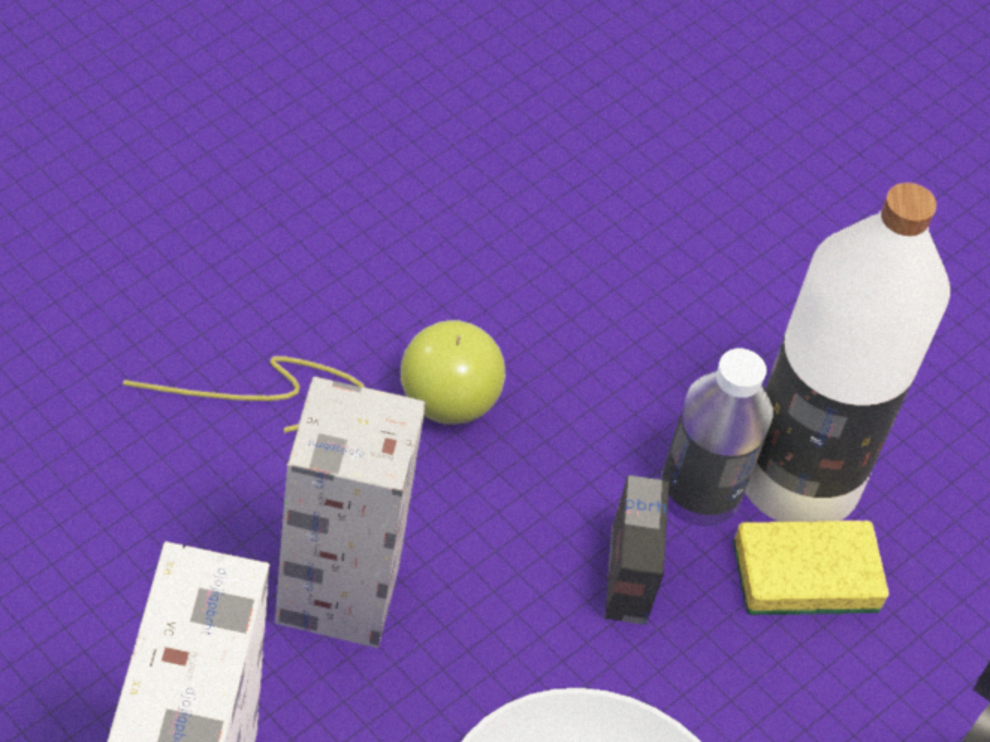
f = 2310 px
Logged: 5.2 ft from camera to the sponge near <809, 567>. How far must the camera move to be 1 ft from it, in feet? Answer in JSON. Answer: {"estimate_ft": 4.2}
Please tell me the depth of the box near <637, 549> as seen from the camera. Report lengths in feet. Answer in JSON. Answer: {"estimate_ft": 5.1}
